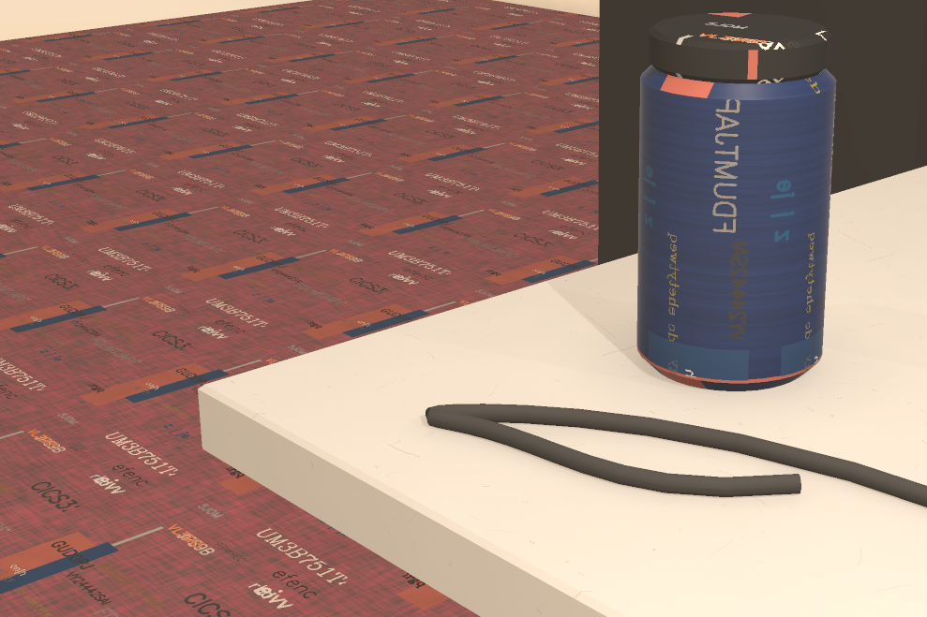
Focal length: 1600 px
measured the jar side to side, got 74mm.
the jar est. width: 74mm
